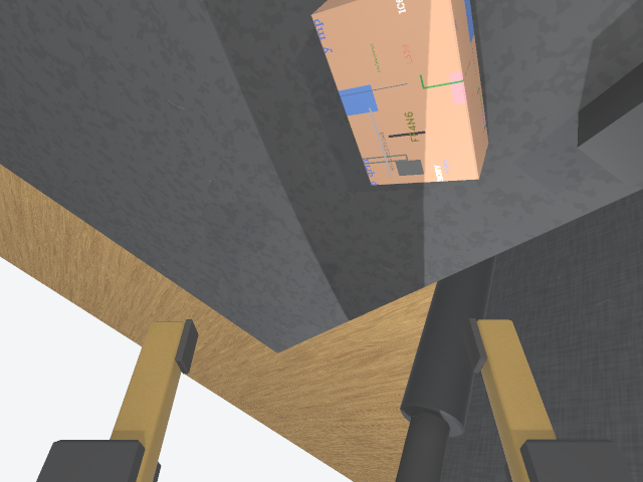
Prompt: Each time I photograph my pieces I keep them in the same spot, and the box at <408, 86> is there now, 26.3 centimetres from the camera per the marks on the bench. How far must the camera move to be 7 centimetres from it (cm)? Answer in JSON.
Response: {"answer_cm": 19.3}

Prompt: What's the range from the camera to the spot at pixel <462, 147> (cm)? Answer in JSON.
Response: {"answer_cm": 27.8}

